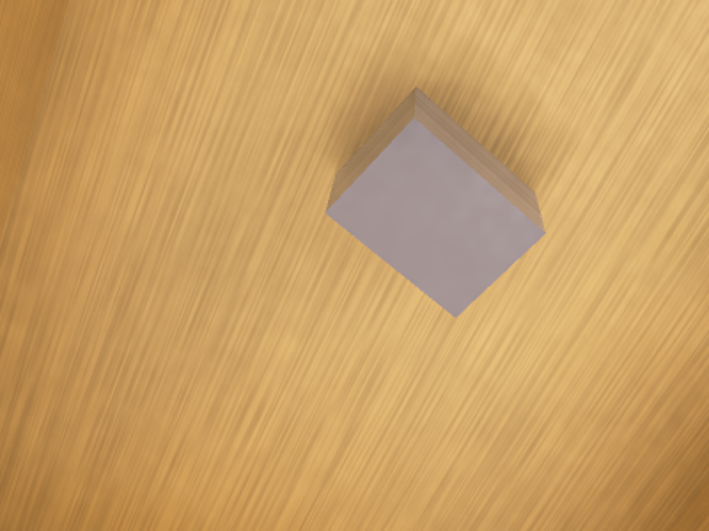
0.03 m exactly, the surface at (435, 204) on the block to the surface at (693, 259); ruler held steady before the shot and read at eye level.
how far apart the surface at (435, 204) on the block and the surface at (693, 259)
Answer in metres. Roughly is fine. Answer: 0.03
